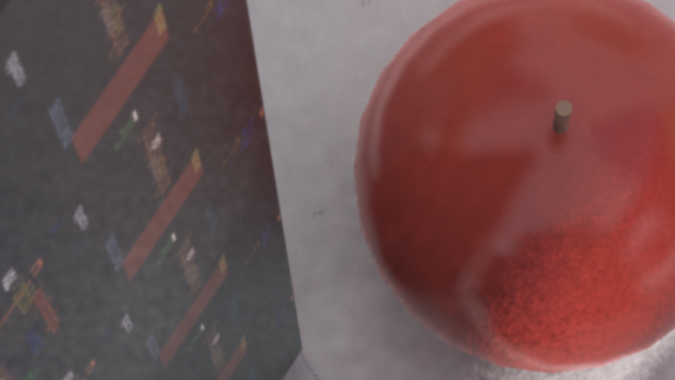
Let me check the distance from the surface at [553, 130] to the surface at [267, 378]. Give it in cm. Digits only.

7

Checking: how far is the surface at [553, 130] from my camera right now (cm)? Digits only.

45.3

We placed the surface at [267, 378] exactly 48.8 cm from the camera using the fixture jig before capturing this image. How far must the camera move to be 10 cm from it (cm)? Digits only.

38.8

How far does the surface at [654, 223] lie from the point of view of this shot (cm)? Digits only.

45.4

